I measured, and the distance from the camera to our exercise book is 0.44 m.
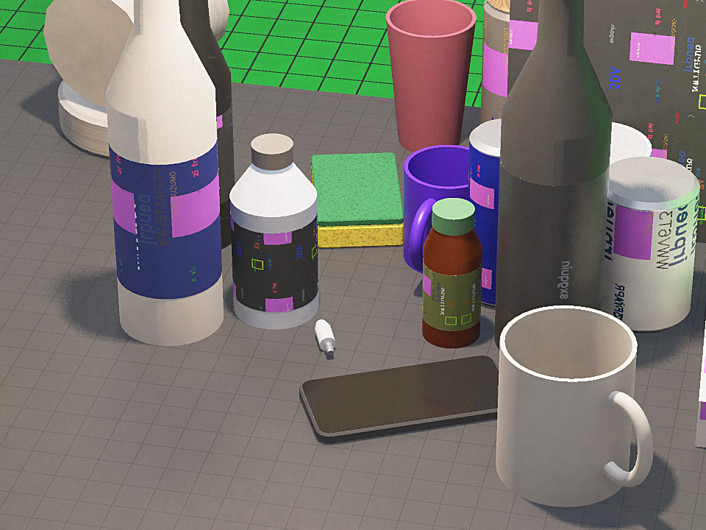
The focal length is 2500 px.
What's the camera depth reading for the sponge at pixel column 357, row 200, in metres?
1.93

